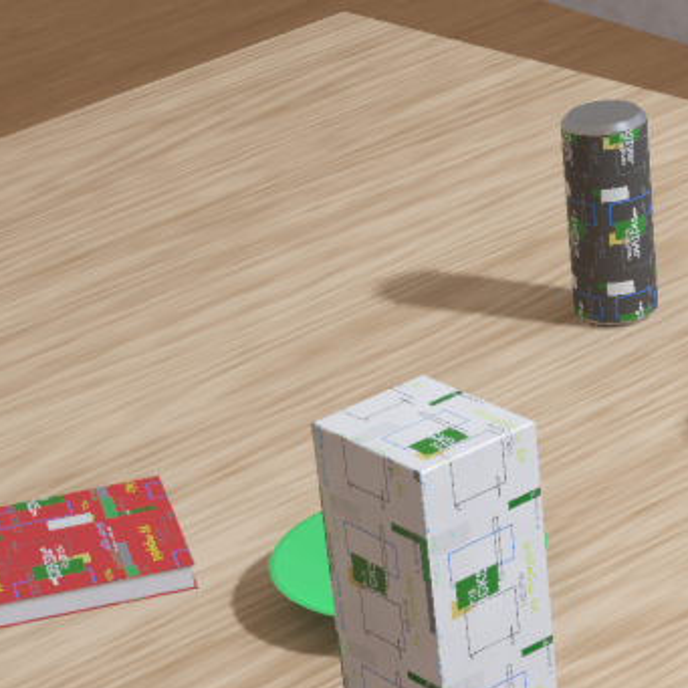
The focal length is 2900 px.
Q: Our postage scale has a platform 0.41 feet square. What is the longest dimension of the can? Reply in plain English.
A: It comes to about 0.5 feet.
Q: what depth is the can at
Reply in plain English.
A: That's 5.9 feet.
